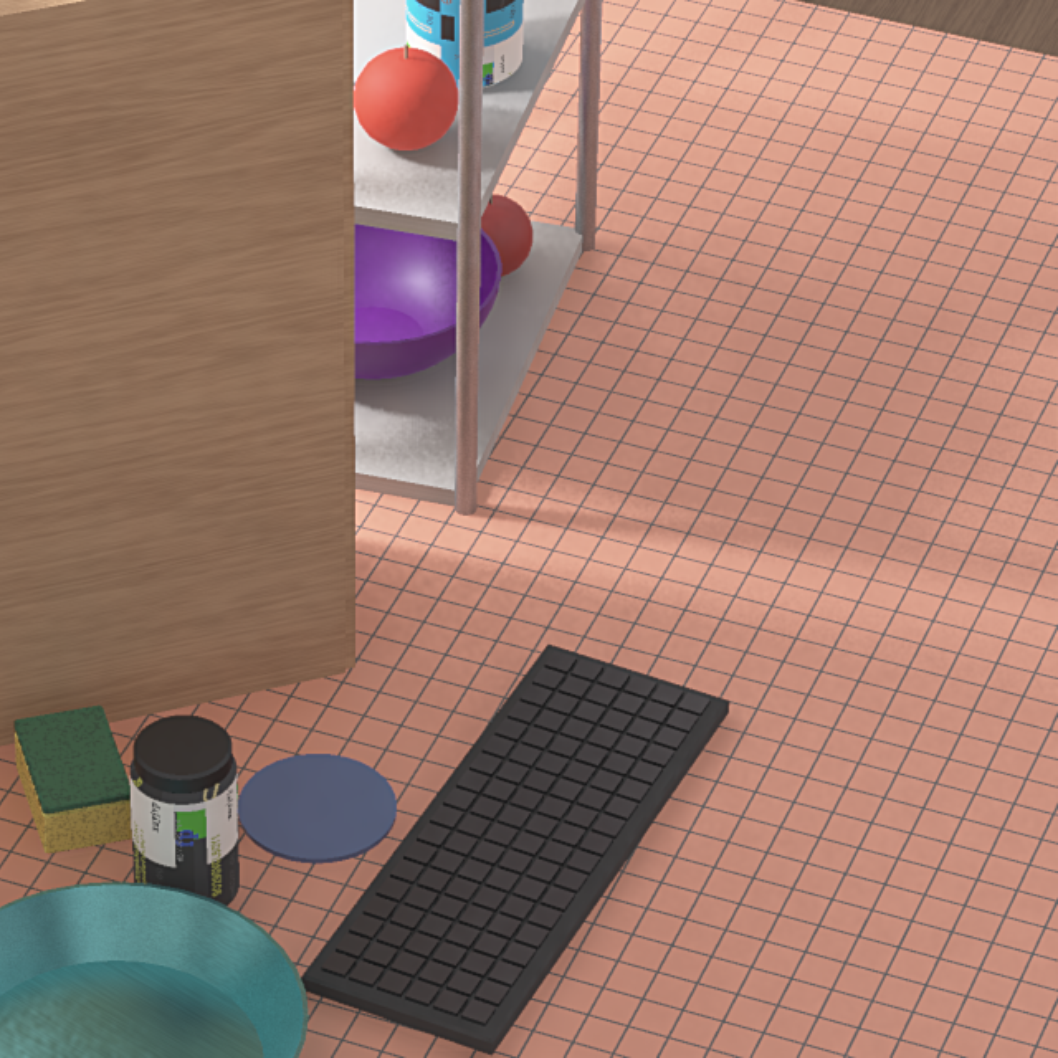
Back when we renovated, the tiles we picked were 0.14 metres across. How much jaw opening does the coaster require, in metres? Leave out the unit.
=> 0.1
